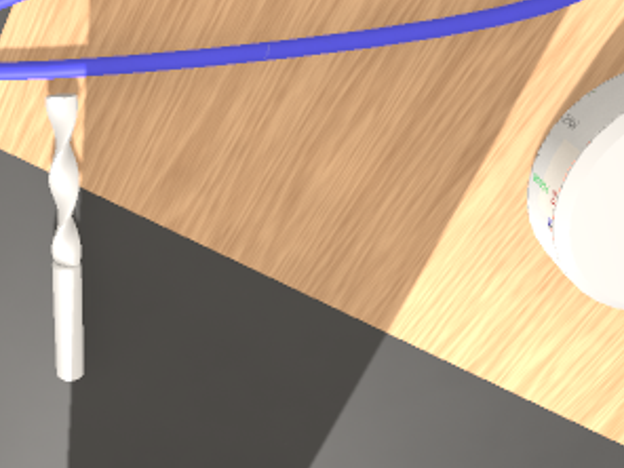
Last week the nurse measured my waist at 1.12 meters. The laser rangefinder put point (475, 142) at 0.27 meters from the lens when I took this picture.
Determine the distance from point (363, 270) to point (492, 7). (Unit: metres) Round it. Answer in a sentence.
I get 0.09 meters.
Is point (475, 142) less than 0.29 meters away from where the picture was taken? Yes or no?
Yes
